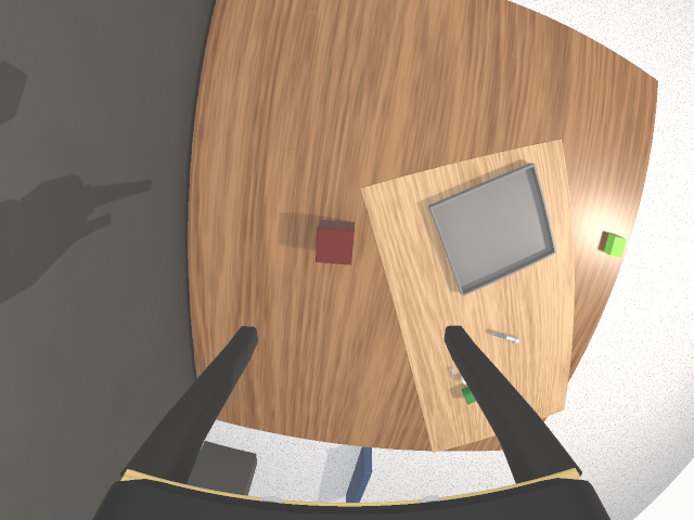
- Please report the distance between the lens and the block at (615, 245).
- 0.402 metres
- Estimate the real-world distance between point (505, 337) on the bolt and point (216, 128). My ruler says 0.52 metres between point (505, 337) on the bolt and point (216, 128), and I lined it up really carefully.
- 0.52 metres
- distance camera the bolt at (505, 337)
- 0.467 metres
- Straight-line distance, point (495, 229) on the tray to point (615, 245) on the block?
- 0.225 metres
